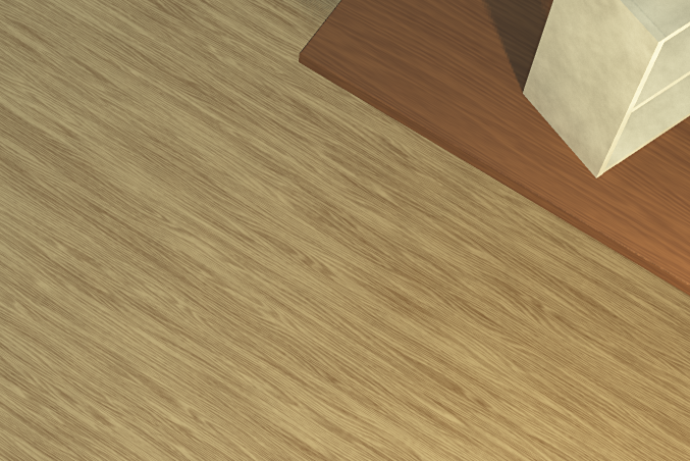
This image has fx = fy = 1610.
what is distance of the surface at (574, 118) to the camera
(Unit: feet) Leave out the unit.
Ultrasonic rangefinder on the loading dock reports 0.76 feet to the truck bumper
7.7

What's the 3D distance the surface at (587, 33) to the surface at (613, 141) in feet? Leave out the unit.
0.6

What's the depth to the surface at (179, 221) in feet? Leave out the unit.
10.3

